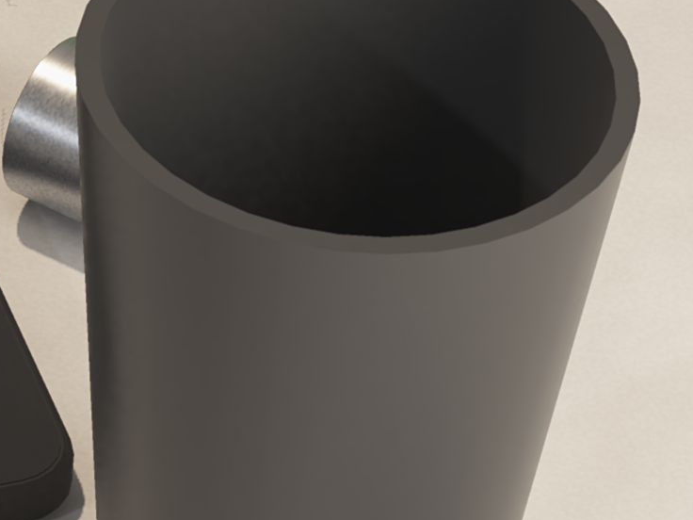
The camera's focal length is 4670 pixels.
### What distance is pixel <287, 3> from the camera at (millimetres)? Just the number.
596

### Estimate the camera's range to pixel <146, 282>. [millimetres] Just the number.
558

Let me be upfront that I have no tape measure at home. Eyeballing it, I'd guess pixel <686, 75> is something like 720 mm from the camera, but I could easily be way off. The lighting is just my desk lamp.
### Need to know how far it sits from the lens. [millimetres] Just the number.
756

